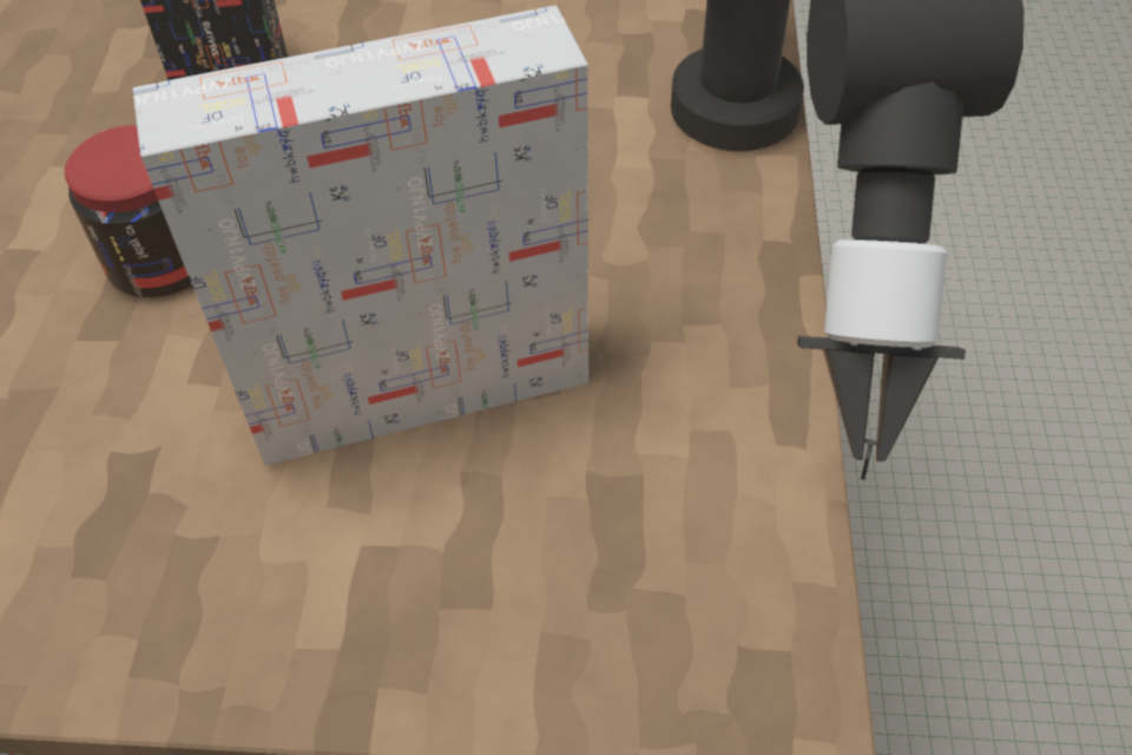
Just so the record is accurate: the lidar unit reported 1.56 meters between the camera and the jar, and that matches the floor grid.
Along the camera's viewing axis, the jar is 1.56 meters out.
